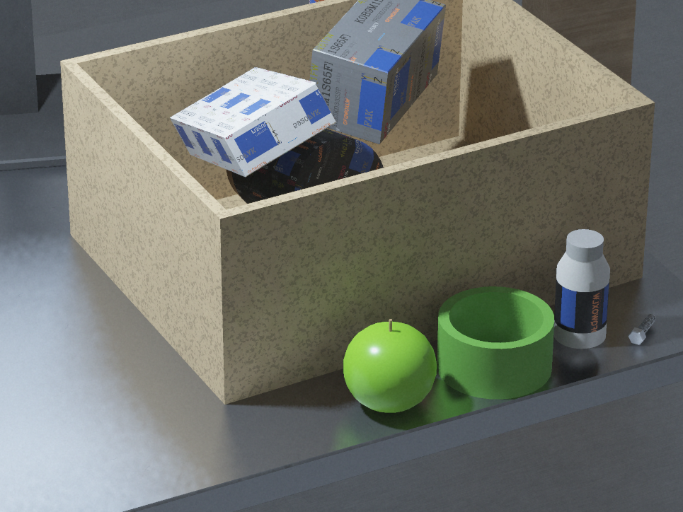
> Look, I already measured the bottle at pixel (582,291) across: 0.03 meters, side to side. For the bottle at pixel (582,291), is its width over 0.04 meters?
No.
